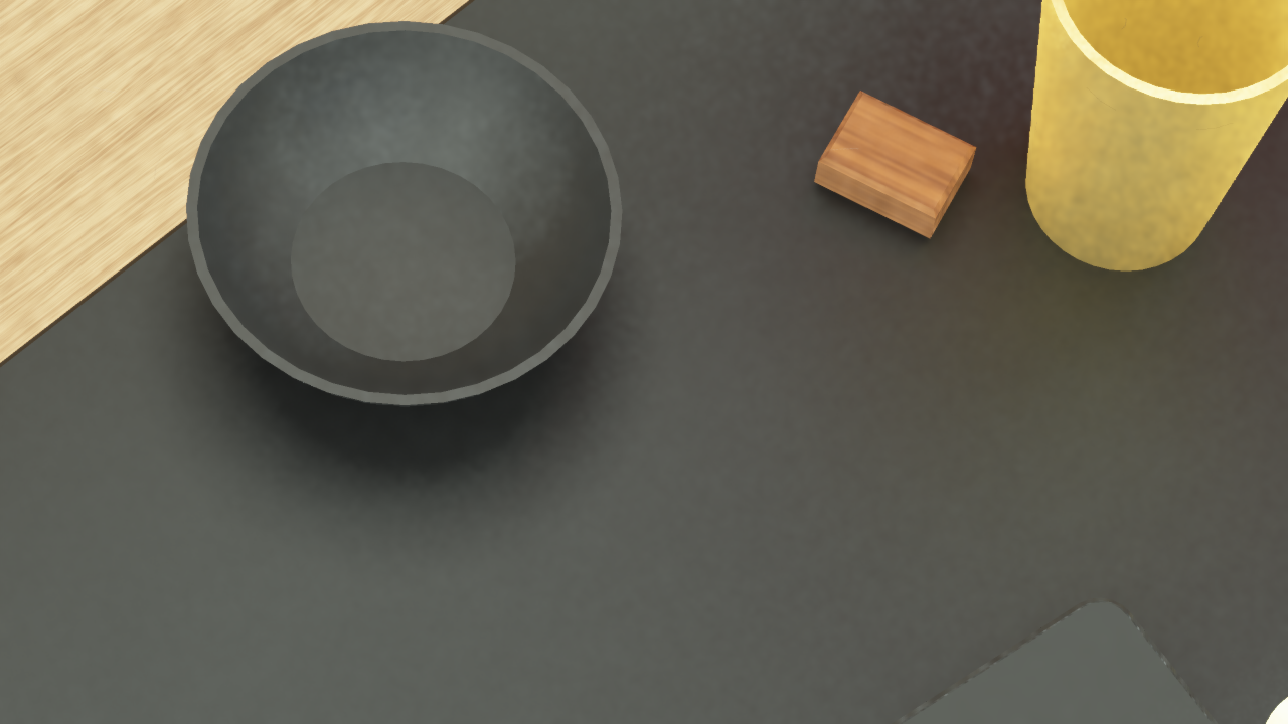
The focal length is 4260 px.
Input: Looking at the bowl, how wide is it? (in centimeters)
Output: 11.6
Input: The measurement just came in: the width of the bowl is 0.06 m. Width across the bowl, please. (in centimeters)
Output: 6
